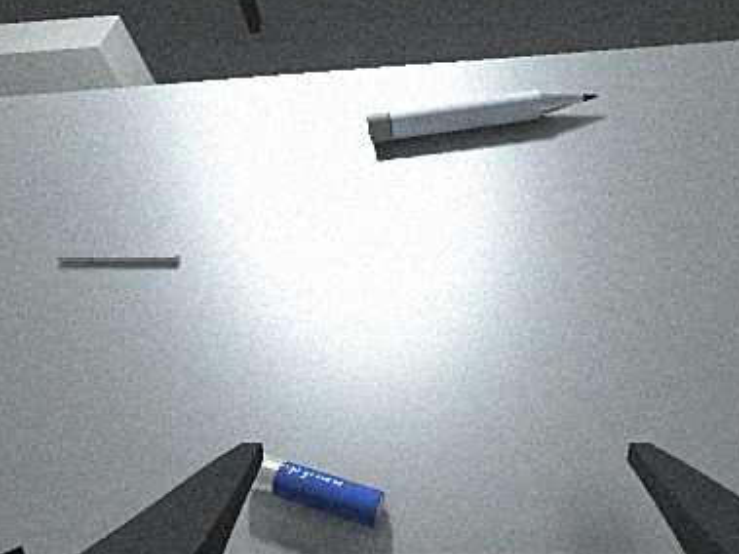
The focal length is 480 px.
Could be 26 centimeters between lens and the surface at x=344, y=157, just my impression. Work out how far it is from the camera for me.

Approx. 25.7 centimeters

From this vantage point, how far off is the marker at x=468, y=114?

Approx. 24.7 centimeters

